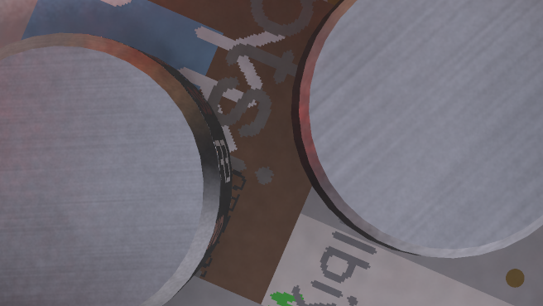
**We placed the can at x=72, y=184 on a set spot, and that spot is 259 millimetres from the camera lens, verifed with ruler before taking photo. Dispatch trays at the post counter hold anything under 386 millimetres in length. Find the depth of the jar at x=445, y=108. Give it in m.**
0.174

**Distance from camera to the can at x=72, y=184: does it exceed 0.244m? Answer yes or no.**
yes

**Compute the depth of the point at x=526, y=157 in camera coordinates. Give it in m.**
0.173

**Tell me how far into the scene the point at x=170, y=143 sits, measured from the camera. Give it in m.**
0.256

